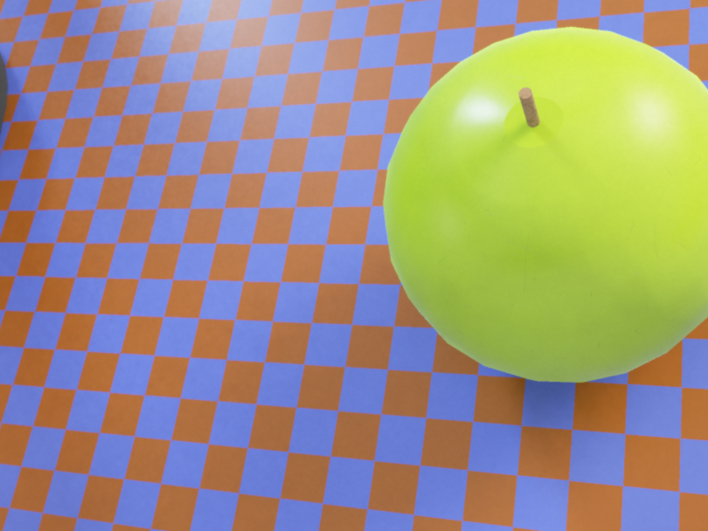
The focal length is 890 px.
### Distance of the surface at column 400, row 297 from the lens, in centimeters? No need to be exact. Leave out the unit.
25

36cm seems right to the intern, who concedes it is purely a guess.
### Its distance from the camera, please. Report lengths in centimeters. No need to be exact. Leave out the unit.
25

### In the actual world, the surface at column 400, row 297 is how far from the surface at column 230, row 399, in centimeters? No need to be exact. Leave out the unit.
6

